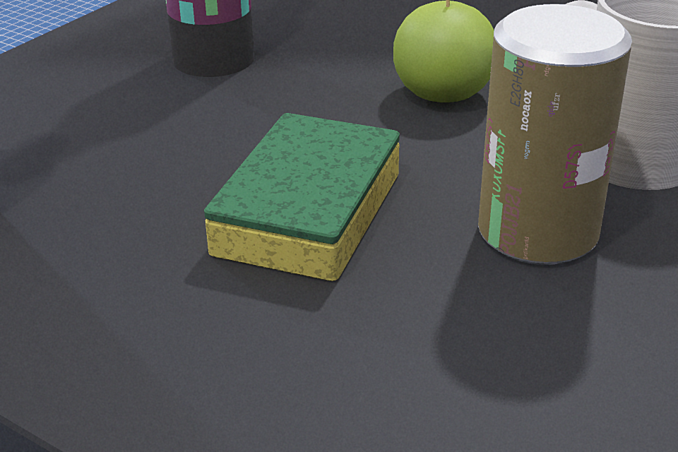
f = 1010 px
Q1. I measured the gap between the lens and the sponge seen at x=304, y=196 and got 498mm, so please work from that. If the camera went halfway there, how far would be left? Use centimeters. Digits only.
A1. 24.9

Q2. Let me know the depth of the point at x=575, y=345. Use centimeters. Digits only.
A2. 44.8

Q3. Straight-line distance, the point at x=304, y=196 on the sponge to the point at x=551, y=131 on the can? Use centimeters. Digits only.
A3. 12.5

